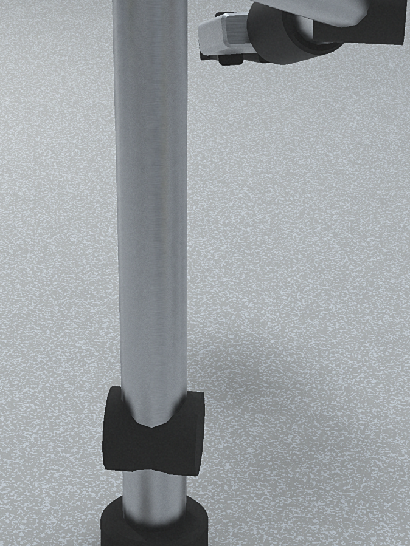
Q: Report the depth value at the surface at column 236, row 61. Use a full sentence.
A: Measured from the camera, the surface at column 236, row 61 is 132.6 centimetres away.
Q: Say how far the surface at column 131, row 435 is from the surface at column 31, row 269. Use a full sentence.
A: The surface at column 131, row 435 and the surface at column 31, row 269 are 62.1 centimetres apart.
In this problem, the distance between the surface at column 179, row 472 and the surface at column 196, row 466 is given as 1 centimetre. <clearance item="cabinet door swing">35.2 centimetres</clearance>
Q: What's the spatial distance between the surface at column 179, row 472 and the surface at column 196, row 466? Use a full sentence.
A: The 3D distance between the surface at column 179, row 472 and the surface at column 196, row 466 comes to 1 centimetre.
